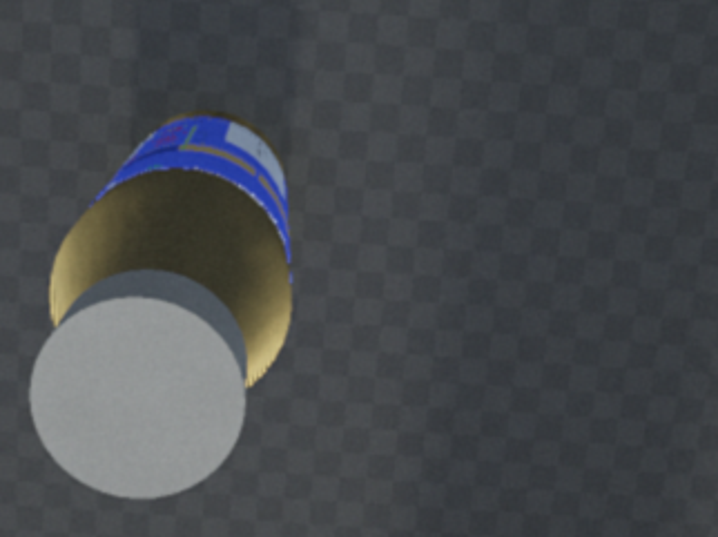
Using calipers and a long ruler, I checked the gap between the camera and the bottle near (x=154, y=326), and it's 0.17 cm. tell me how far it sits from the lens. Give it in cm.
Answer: It looks closer to 13.3 cm, so I'd double-check that 0.17 cm.
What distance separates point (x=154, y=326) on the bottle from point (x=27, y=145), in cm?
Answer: That's roughly 15.2 cm.
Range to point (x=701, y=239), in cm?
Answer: Its depth is about 28.7 cm.
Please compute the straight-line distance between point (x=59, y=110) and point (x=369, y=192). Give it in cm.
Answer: It comes to 9 cm.
